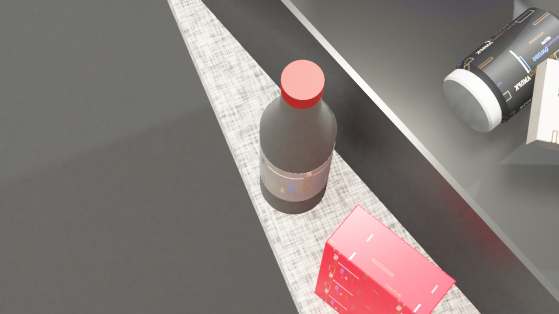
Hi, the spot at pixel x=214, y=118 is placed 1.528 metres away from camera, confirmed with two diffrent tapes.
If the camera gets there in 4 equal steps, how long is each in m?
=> 0.382 metres
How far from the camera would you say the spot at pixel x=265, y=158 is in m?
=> 0.73 metres
